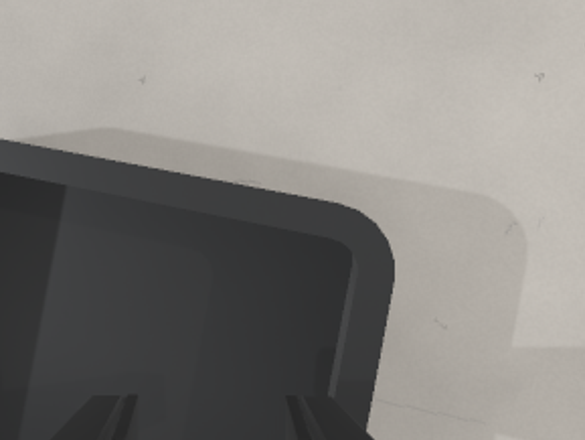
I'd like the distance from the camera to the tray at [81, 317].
roughly 15.6 centimetres
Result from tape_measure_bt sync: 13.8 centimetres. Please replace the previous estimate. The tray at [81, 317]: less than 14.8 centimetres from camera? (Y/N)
Y
